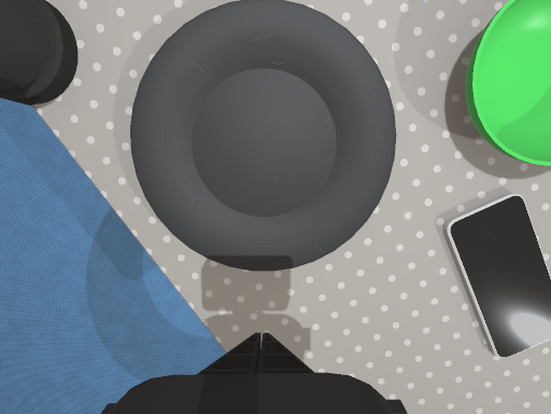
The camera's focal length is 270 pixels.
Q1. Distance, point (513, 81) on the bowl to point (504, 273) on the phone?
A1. roughly 17.4 cm

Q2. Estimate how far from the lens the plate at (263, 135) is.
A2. roughly 23.9 cm

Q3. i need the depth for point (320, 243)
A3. roughly 24.3 cm

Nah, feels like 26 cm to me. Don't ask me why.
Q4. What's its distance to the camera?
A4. roughly 24.3 cm

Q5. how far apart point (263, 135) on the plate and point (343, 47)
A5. roughly 9.7 cm

